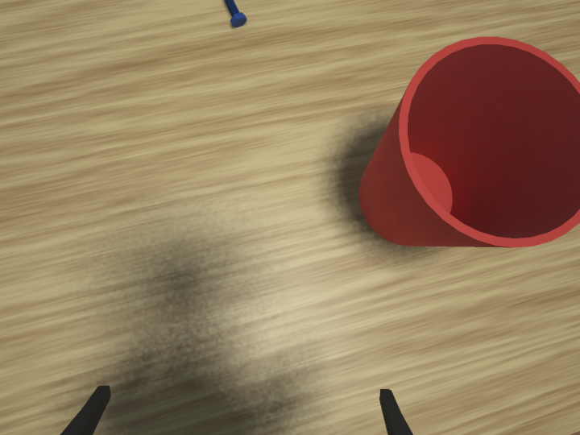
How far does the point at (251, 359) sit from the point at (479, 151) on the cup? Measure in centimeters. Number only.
14.7
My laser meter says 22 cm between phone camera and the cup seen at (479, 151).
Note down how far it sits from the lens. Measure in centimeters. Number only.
22
